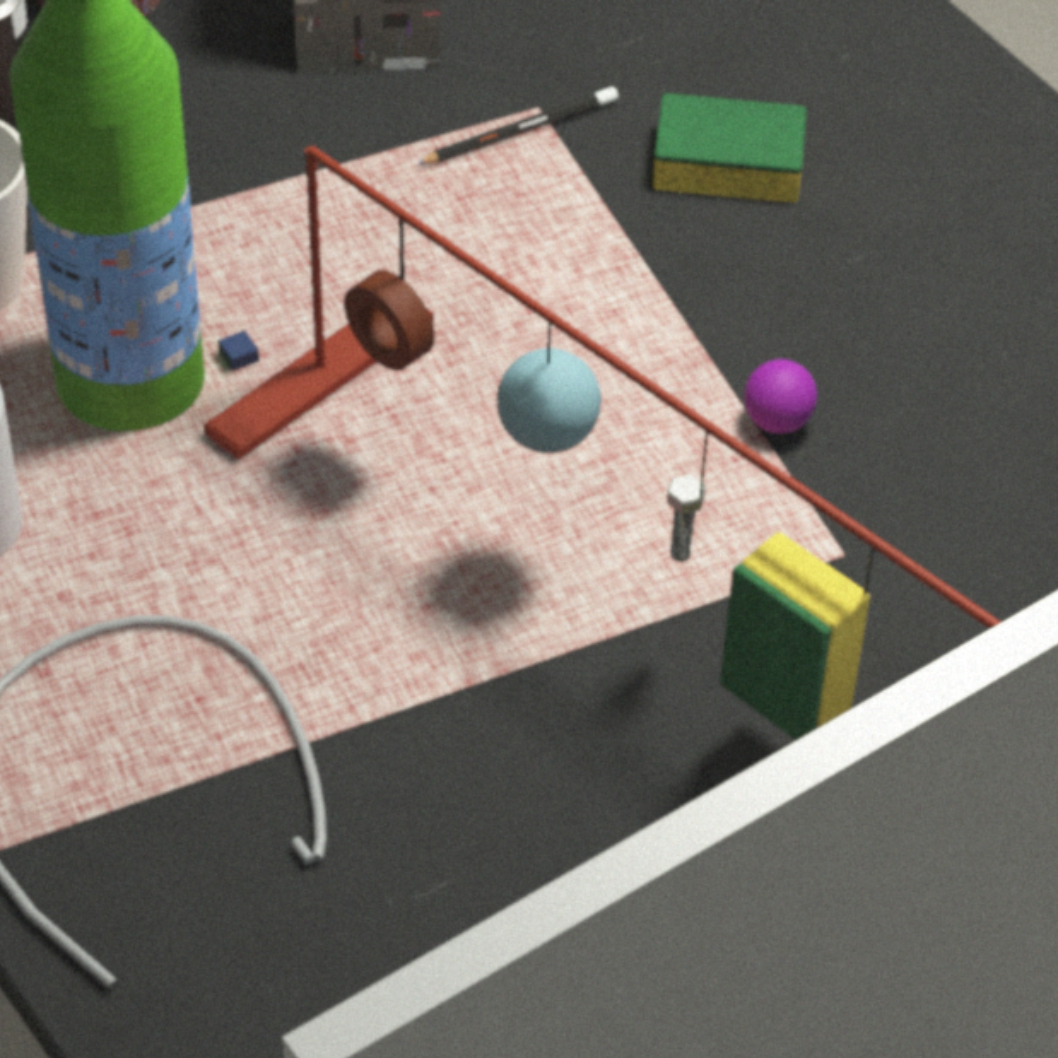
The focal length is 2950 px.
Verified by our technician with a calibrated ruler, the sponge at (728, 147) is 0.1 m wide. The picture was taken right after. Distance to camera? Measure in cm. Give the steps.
Real span ≈ 10.0 cm (from the question)
Opposite edges: (656, 141), (802, 154)
Apparent span = √((802 - 656)² + (154 - 141)²) = 147 px
Distance = focal length · real span / apparent span = 2950 · 10.0 / 147 = 200.7 cm
